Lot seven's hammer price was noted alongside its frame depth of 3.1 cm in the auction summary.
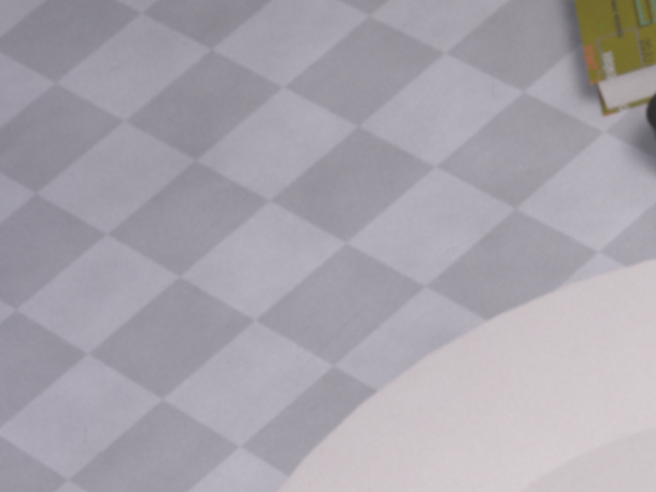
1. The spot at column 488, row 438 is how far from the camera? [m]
1.33 meters.
